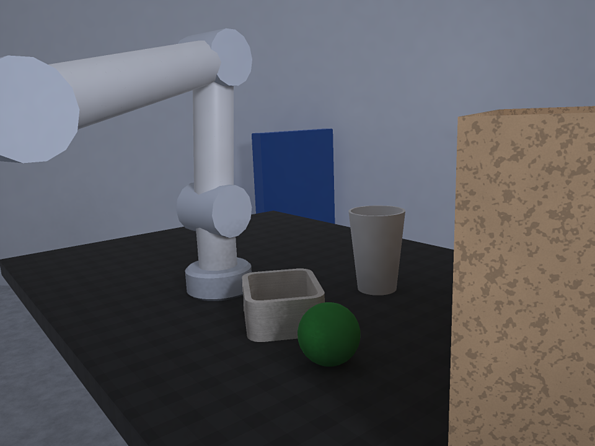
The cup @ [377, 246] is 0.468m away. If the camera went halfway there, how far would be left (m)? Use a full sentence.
It works out to 0.234m.
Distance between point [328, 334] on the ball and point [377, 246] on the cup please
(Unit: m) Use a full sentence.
The segment joining point [328, 334] on the ball and point [377, 246] on the cup has a length of 0.155m.
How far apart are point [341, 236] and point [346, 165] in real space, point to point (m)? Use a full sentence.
The distance from point [341, 236] to point [346, 165] is 1.53m.
